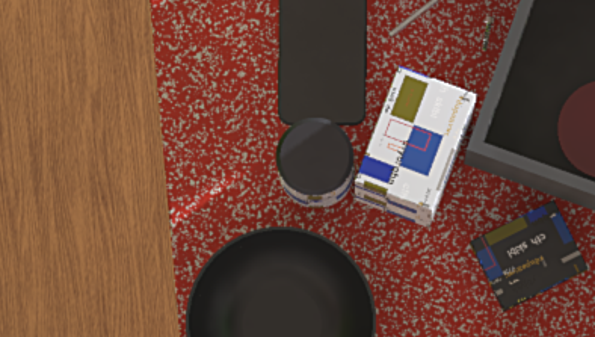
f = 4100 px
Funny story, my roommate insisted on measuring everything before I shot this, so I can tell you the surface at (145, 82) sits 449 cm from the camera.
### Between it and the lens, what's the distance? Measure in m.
4.49 metres

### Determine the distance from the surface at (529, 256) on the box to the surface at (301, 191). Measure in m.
0.22 metres

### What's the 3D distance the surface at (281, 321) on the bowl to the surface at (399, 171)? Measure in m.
0.22 metres

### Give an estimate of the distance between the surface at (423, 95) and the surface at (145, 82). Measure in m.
1.12 metres

